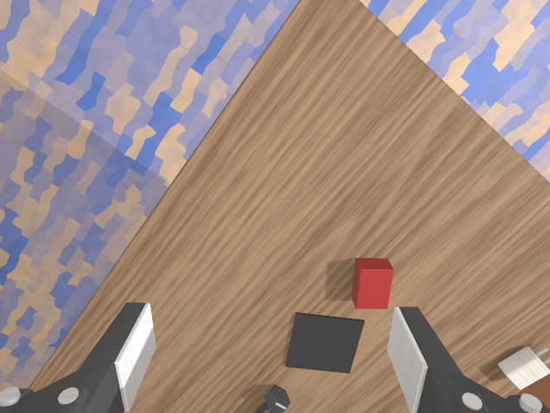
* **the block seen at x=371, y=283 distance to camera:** 40.3cm
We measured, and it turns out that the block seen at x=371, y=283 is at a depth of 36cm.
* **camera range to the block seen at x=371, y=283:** 36cm
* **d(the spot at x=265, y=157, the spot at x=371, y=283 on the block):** 16.6cm
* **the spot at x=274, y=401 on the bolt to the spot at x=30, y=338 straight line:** 128.3cm
